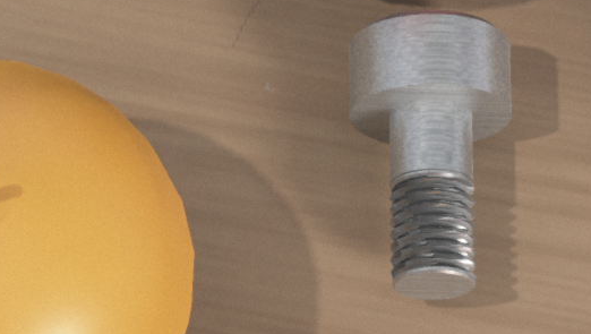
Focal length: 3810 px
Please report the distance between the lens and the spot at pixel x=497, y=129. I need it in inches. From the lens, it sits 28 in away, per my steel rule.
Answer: Depth: 28 in.
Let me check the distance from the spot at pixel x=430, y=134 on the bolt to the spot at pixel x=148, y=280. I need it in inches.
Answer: It comes to 3 in.
